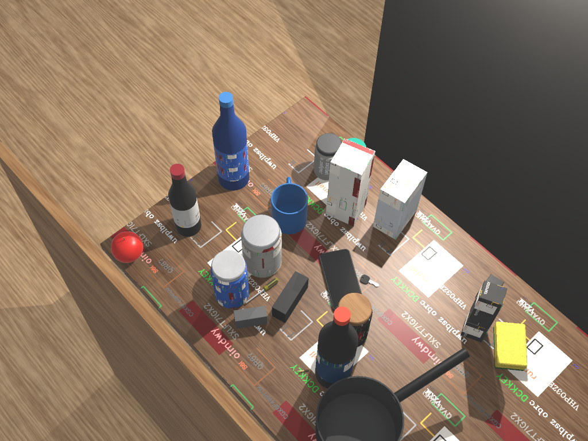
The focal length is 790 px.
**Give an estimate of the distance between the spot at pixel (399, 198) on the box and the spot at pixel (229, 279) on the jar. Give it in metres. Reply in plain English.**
Close to 0.4 m.

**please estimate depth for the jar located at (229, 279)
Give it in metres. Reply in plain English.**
The depth is 1.61 m.

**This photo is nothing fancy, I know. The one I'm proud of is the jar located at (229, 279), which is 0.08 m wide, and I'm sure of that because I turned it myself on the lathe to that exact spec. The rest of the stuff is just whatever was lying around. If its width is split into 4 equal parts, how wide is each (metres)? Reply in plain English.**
Going by the figure you gave, it's 0.02 m.

